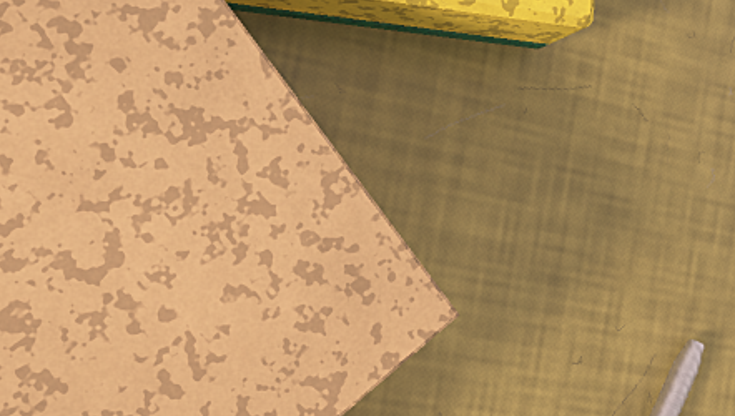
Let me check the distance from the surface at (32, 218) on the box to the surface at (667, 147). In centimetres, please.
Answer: about 16.8 cm
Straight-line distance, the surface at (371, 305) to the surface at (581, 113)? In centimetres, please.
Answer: about 9.8 cm
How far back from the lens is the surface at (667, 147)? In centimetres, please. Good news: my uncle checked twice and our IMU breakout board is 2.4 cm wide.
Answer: about 26.8 cm
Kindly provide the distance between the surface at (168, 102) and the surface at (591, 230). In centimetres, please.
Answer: about 12.5 cm
